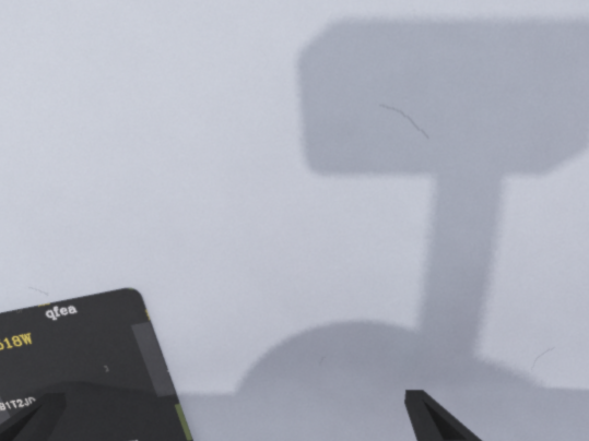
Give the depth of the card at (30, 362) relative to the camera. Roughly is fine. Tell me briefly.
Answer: Approximately 5 inches.
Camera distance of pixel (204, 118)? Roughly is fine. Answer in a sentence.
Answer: The camera is 4 inches from pixel (204, 118).
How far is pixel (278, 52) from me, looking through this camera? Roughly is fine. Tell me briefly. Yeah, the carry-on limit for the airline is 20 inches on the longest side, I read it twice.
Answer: Maybe 4 inches.
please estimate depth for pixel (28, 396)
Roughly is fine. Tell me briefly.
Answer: 5 inches or so.
